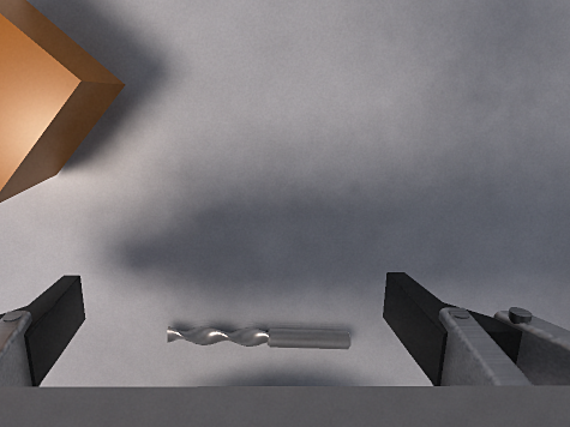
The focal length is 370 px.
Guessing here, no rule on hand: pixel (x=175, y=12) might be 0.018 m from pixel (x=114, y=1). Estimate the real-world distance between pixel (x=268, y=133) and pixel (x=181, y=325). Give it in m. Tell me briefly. Around 0.093 m.
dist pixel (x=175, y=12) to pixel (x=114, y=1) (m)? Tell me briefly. About 0.022 m.
